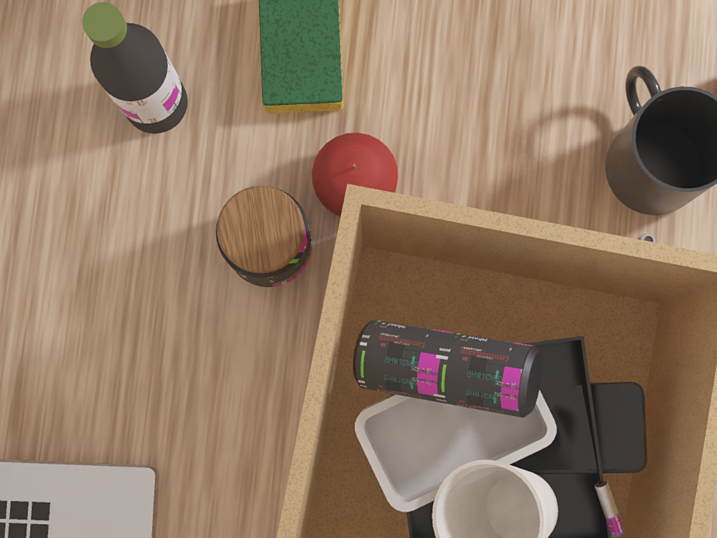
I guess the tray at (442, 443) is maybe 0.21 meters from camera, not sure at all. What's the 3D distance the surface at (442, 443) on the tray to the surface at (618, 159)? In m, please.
around 0.304m

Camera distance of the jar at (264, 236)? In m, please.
around 1.023m

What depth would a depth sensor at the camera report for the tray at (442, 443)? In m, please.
around 0.957m

